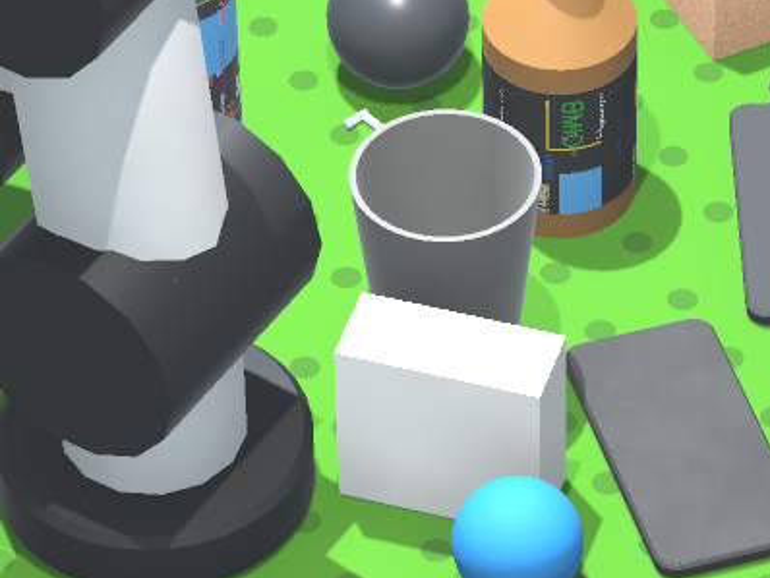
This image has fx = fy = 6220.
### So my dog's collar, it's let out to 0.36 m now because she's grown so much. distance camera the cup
2.76 m

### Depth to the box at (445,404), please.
2.66 m

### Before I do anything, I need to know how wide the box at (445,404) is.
0.1 m

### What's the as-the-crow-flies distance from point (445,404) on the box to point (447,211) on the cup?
0.13 m

